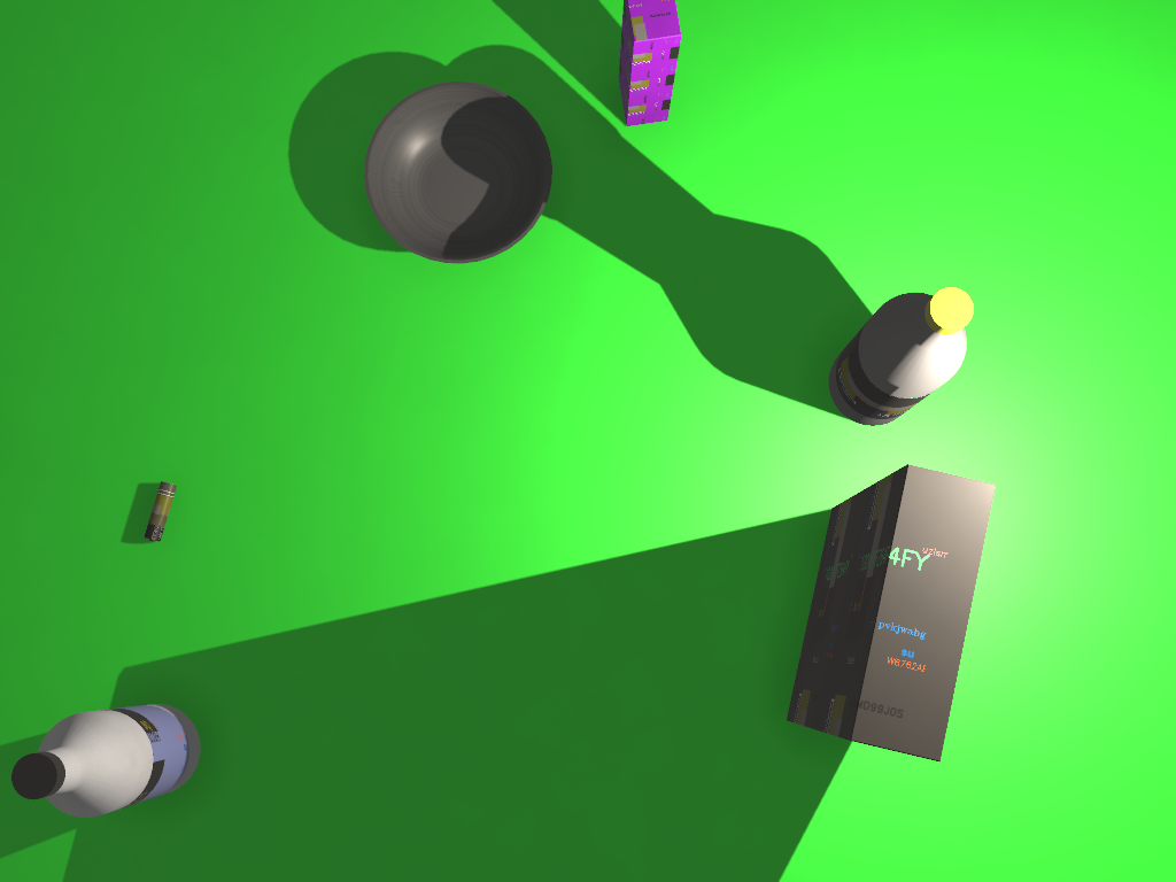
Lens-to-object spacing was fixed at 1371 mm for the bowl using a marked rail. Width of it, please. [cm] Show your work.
Distance from the camera ≈ 137.1 cm (as stated)
Endpoints: (364, 172), (551, 172)
Size in the image = 551 − 364 = 187 px
Focal length ≈ 1590 px
True size = distance from the camera × size in the image / focal length = 137.1 × 187 / 1590 = 16.1 cm
